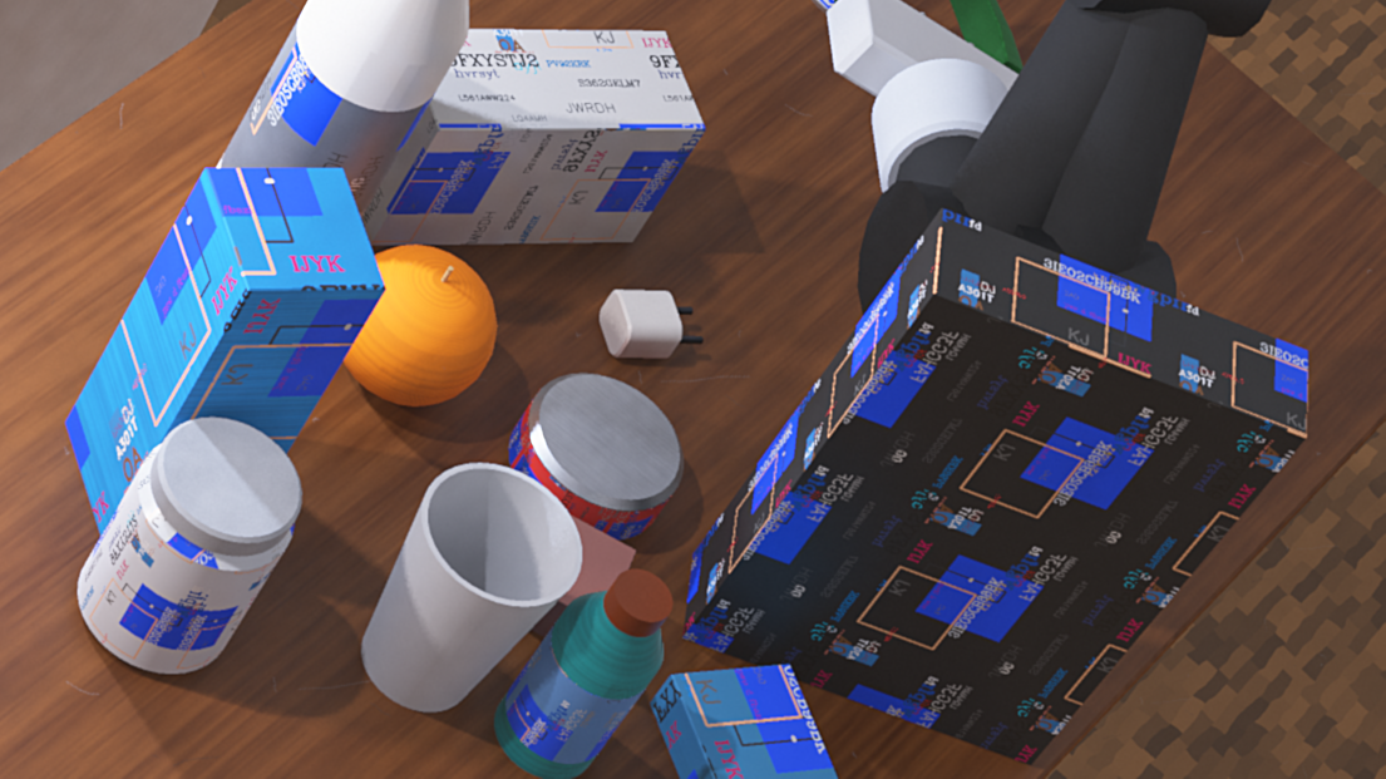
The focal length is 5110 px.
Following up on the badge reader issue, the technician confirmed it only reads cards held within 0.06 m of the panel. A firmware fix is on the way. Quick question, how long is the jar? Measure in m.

0.13 m

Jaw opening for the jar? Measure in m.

0.08 m

